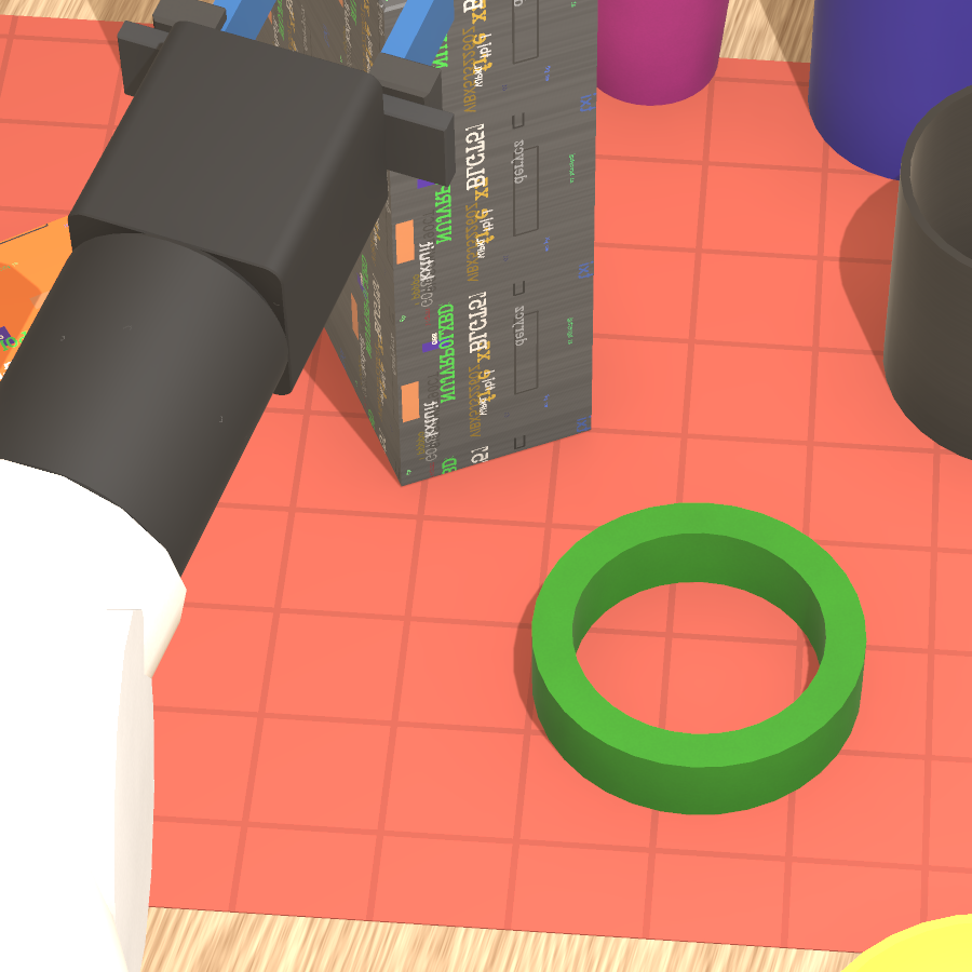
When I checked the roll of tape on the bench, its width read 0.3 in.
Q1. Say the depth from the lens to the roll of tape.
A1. 4.1 ft

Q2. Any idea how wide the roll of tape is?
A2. I think there's been a mix-up: it looks like 0.3 ft, not 0.3 in.

